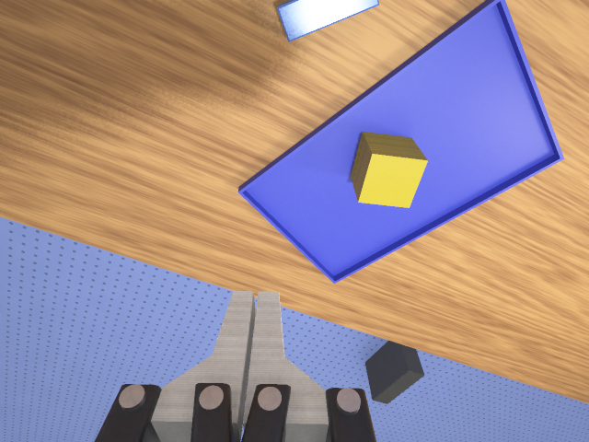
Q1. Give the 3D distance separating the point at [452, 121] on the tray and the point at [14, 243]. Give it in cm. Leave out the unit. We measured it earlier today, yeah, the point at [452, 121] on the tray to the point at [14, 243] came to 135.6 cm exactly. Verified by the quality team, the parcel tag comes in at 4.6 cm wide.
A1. 135.6

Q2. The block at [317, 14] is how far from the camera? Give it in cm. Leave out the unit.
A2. 21.2

